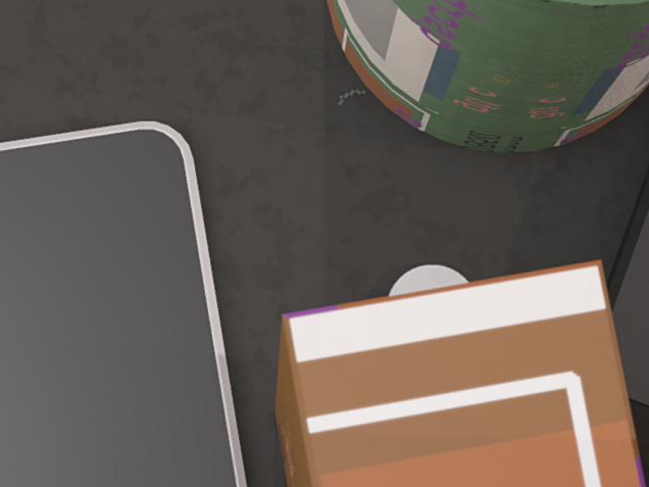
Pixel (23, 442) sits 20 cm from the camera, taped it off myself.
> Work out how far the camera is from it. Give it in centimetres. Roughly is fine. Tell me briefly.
From what you told me, 20 cm.
